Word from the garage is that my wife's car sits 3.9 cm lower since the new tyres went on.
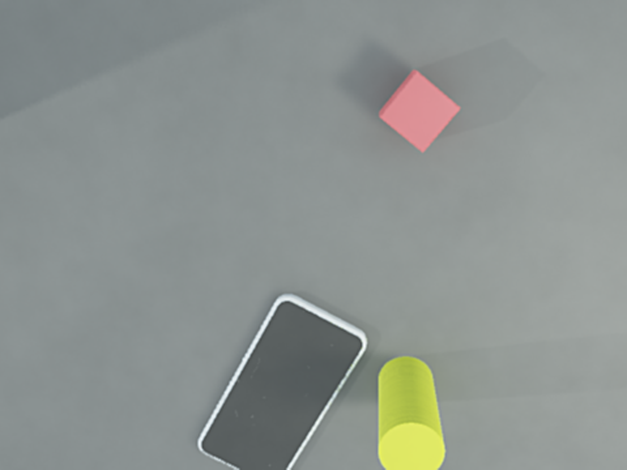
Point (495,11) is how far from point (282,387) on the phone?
30 cm

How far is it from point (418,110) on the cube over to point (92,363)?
31 cm

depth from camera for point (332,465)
47 cm

